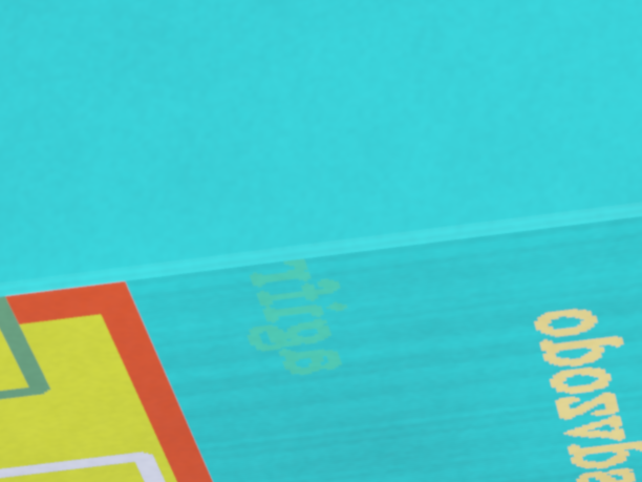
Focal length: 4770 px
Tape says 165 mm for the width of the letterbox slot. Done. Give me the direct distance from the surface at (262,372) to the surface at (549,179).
Around 33 mm, point to point.
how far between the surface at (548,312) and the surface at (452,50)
Approximately 23 mm.
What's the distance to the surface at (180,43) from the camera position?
377 mm, roughly.
